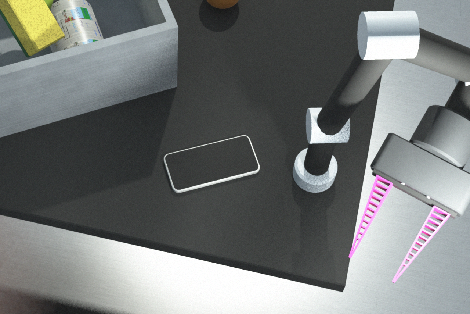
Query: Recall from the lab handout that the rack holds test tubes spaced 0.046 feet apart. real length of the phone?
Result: 0.5 feet.
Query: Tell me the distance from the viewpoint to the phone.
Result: 5.2 feet.
